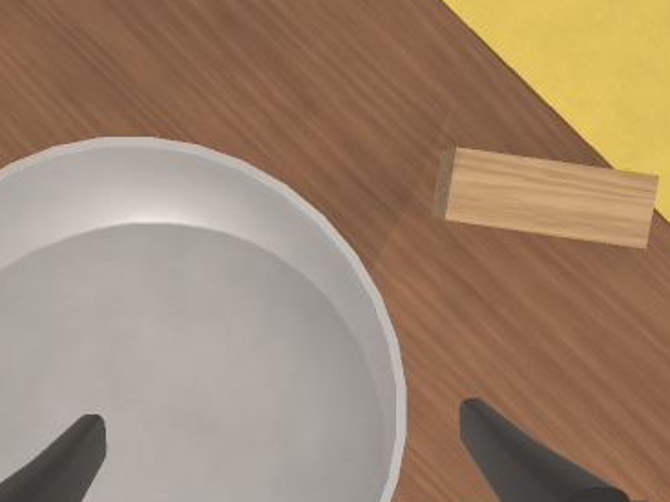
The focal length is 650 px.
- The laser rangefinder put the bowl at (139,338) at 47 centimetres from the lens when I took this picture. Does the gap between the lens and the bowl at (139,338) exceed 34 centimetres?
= Yes.
